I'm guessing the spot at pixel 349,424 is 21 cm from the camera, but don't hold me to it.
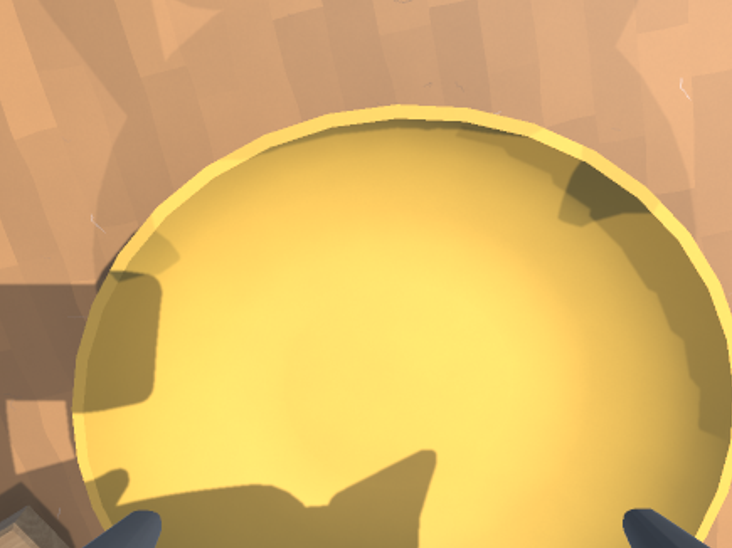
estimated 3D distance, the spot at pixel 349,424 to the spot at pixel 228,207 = 8 cm
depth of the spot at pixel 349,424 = 22 cm
